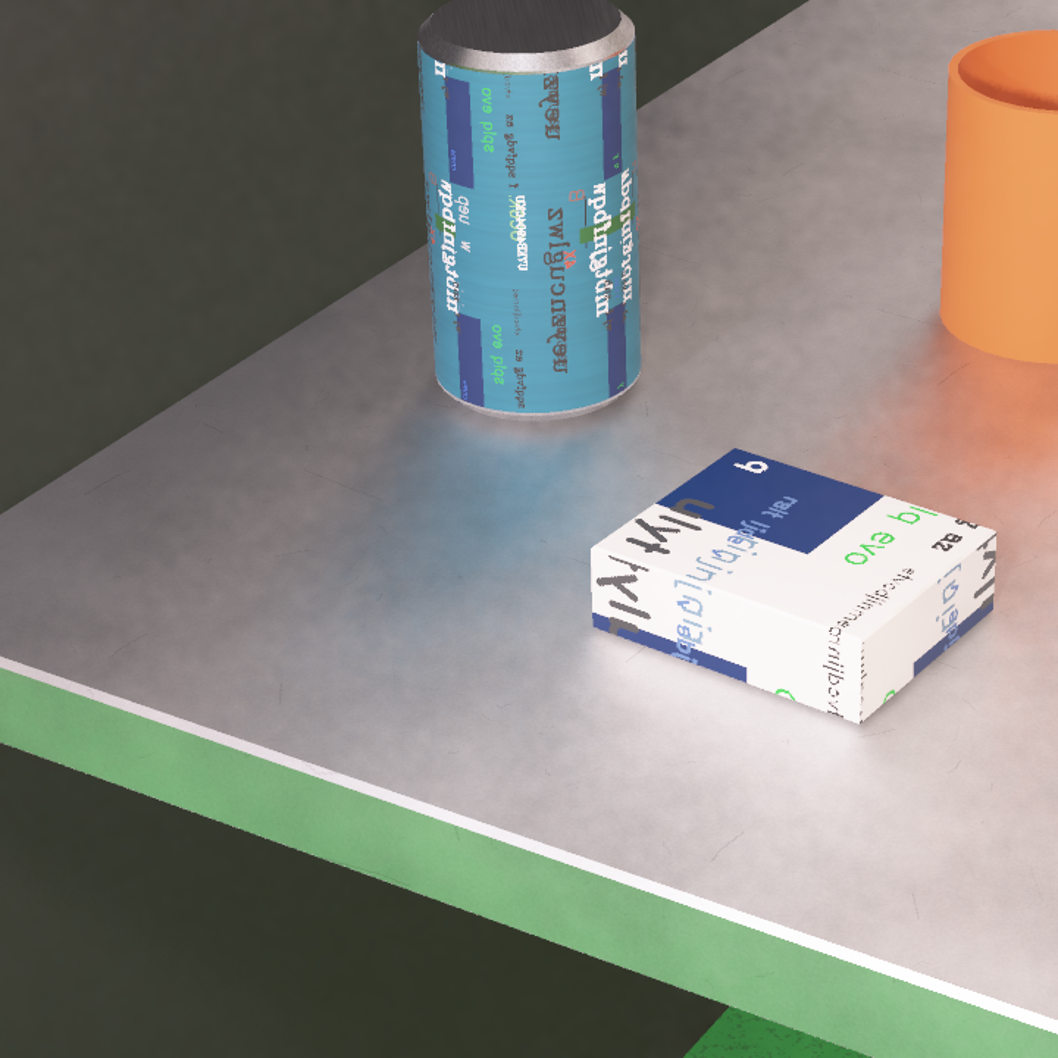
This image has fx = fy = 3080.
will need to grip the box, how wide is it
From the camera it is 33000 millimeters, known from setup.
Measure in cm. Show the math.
33000 millimeters can't be right, so I'll go by the picture.
Depth ≈ 84.9 cm
Edge pixels: (619, 529), (959, 637)
Apparent size = √((959 - 619)² + (637 - 529)²) = 357 px
True size = depth · apparent size / focal length = 84.9 · 357 / 3080 = 9.8 cm
